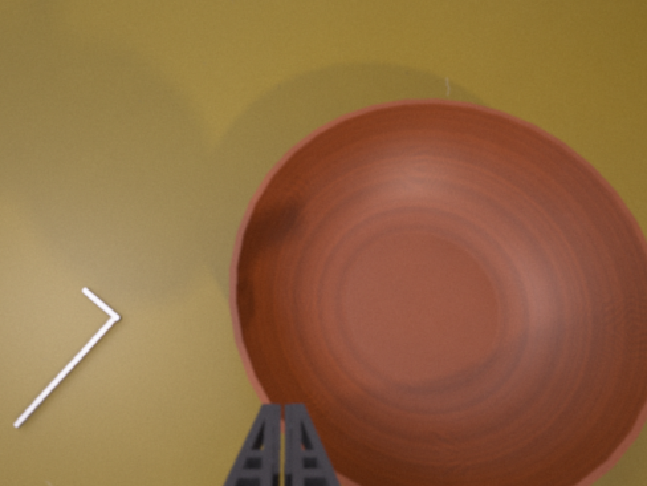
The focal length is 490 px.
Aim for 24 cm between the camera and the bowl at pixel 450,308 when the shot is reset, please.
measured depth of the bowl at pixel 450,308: 26 cm
